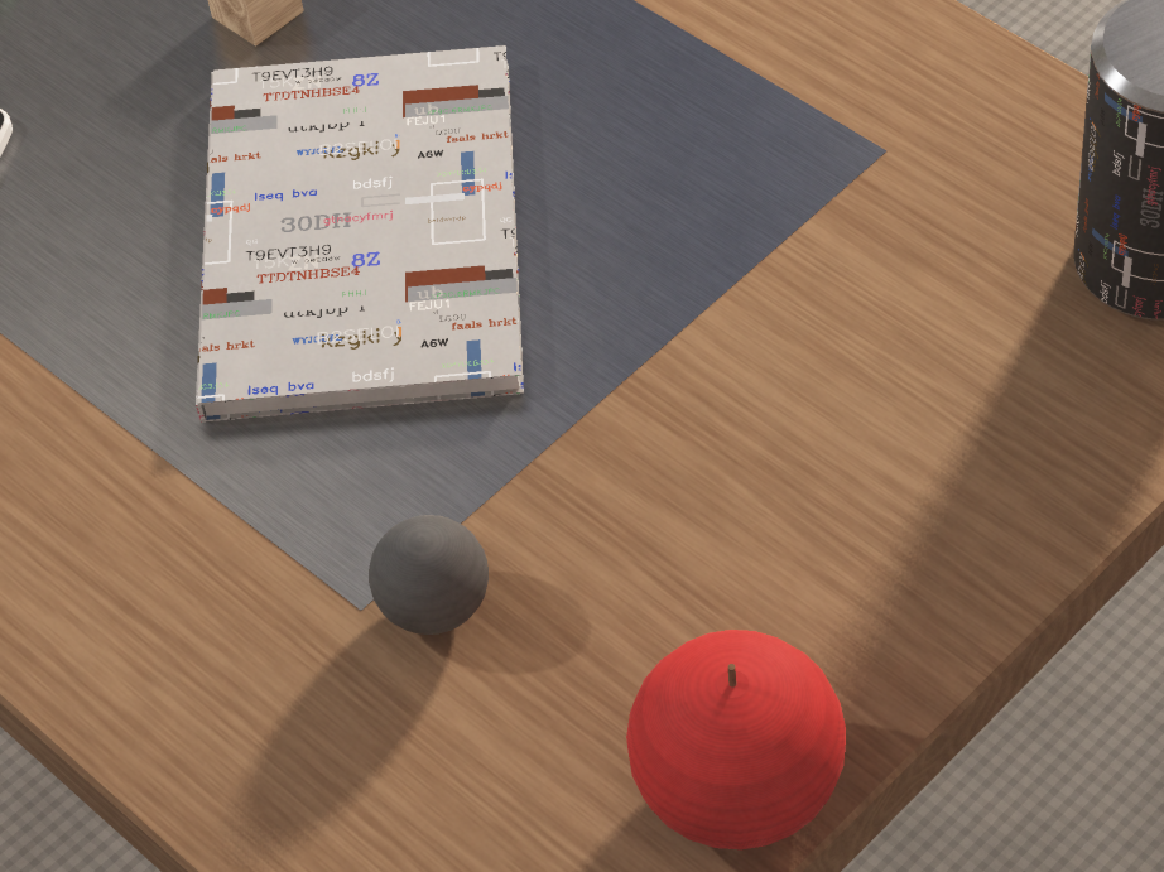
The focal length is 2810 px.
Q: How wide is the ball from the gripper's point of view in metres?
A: 0.042 m.
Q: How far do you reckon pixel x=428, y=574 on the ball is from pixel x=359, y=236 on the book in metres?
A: 0.193 m.
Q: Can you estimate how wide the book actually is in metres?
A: 0.126 m.
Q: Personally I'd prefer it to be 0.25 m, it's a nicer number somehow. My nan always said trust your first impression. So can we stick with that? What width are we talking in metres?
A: 0.126 m.
